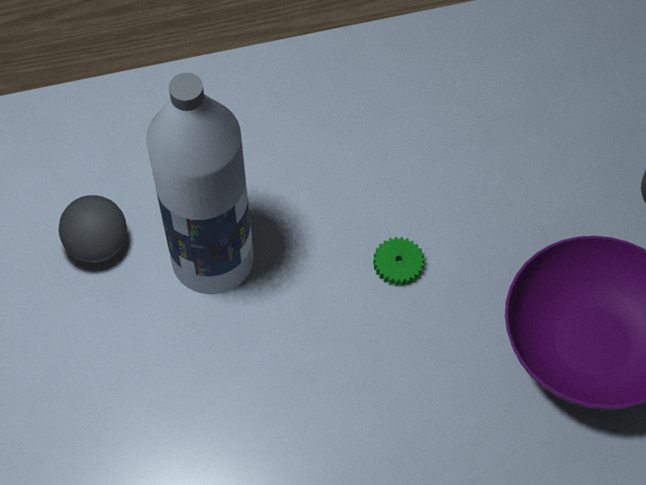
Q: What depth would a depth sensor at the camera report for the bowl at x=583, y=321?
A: About 4.7 feet.
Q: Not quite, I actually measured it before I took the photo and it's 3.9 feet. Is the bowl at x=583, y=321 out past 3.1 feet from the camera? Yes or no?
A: Yes.
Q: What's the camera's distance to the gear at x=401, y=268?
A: About 4 feet.
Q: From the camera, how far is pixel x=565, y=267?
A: About 3.9 feet.
